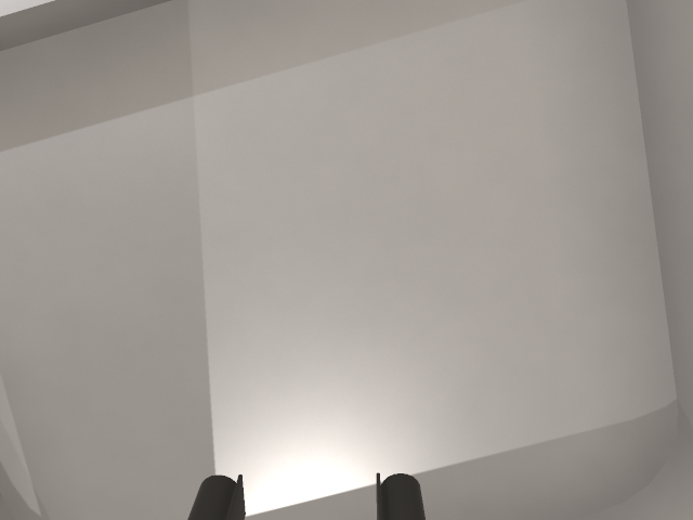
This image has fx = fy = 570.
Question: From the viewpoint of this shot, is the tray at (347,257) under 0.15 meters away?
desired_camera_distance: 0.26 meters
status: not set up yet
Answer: no

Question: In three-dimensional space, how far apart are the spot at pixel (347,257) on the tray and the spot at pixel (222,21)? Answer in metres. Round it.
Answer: 0.1

